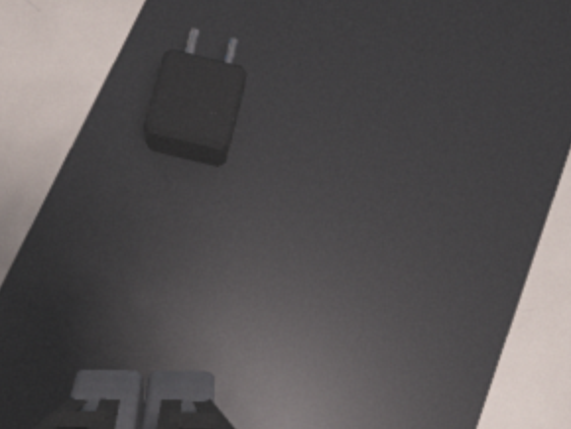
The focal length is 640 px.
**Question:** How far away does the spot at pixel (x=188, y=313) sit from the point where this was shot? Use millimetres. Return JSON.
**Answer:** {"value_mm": 289}

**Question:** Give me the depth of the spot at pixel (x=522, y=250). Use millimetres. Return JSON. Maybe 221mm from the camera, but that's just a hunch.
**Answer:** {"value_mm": 324}

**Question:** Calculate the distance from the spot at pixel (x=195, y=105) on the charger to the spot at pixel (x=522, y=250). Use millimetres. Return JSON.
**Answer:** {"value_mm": 171}

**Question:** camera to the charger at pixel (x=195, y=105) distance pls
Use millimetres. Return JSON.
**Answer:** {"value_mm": 292}

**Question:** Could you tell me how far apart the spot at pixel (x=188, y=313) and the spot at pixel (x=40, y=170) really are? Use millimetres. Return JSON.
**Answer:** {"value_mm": 99}

